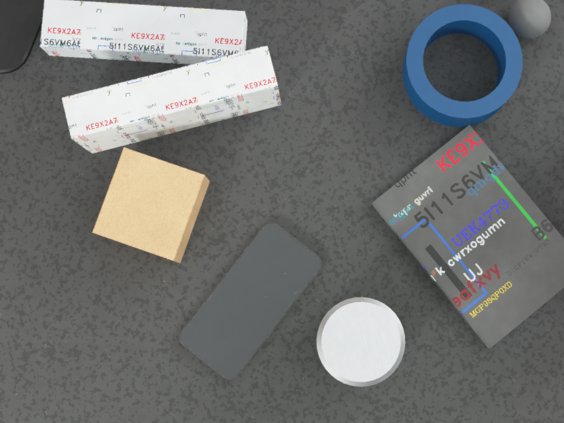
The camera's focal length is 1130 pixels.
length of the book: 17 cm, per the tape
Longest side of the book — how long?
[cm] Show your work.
Real span = 17.0 cm, as given
There's nothing to calculate: the length is 17.0 cm.
